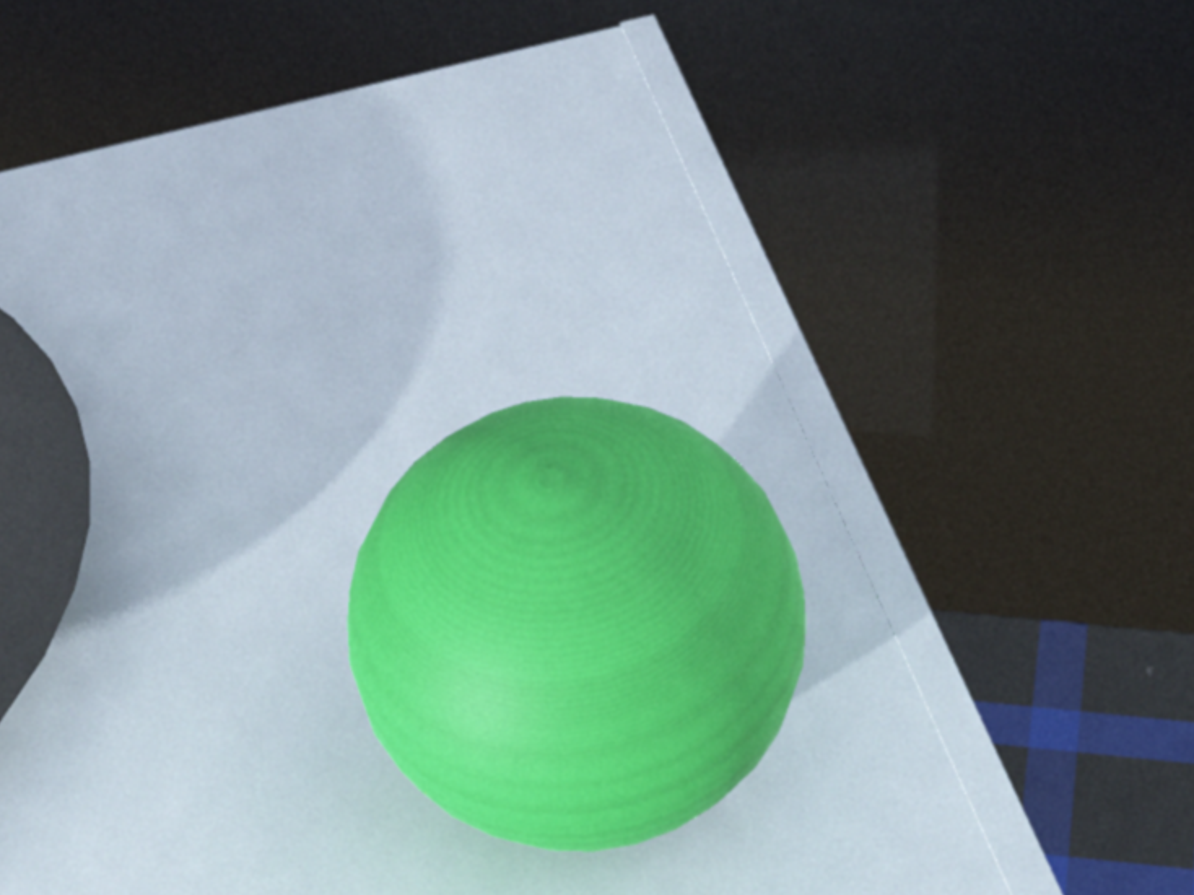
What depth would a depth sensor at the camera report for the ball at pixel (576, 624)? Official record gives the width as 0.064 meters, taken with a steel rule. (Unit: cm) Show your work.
True span ≈ 6.4 cm (as stated)
Endpoints: (347, 624), (806, 624)
Span in the image = 806 − 347 = 459 px
Focal length ≈ 2220 px
Depth = focal length × true span ÷ span in the image = 2220 × 6.4 ÷ 459 = 31.0 cm
